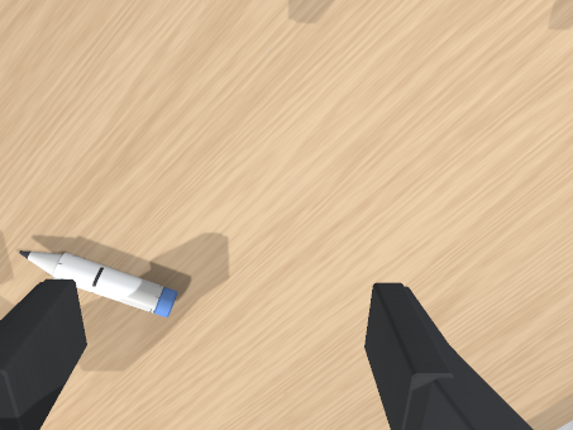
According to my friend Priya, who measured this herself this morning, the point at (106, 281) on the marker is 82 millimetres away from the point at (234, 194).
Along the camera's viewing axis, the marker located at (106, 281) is 221 millimetres out.
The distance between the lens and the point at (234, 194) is 221 millimetres.
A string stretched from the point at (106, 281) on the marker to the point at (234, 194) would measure 82 millimetres.
